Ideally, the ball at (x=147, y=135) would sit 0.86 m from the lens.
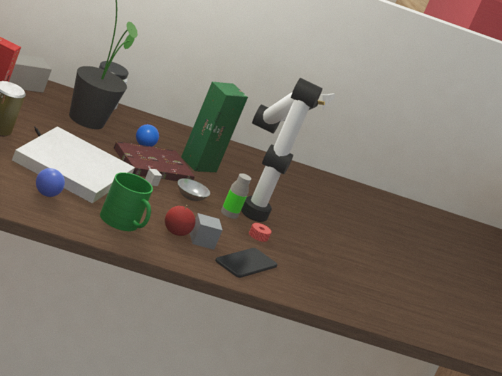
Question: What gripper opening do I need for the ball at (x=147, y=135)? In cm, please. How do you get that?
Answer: Depth: about 445.3 cm
Endpoints: (135, 135), (158, 135)
Size in the image = 158 - 135 = 23 px
Focal length: about 1820 px
Actual size = depth * size in the image / focal length = 445.3 * 23 / 1820 = 5.6 cm
